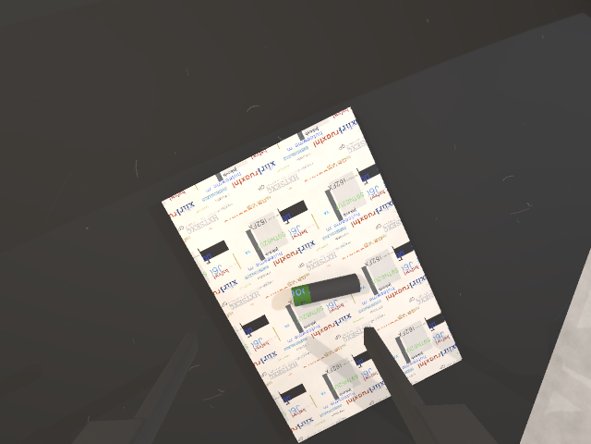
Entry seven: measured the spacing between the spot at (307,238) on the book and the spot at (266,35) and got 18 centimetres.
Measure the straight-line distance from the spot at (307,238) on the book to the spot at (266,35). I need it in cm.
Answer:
18 cm
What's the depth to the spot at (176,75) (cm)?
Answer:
26 cm
